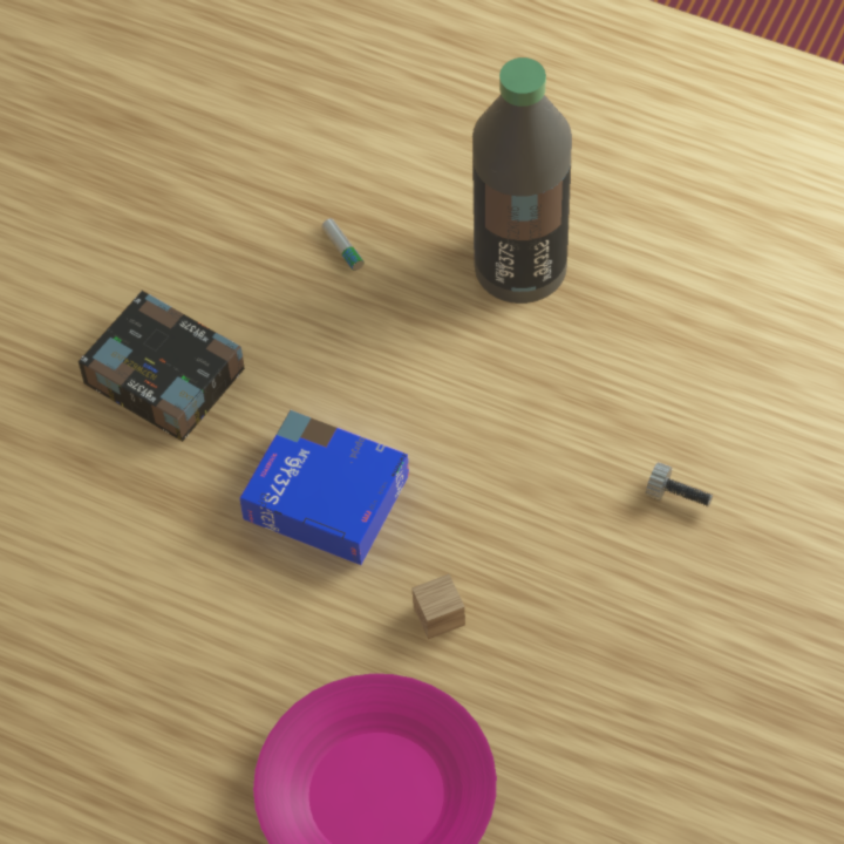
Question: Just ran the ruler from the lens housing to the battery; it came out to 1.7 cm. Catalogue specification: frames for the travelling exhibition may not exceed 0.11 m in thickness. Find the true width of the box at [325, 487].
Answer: 0.09 m

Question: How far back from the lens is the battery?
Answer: 1.7 cm can't be right. It looks like about 1.74 m.

